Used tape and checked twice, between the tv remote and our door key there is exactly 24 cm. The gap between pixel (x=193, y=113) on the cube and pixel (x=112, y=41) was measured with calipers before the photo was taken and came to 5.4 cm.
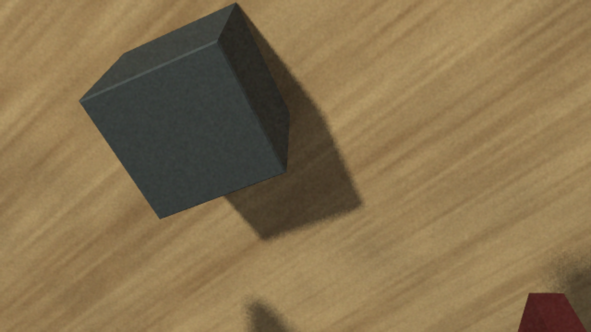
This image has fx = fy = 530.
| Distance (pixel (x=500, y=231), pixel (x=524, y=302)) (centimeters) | 4.1 |
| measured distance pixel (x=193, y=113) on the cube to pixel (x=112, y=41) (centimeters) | 5.4 |
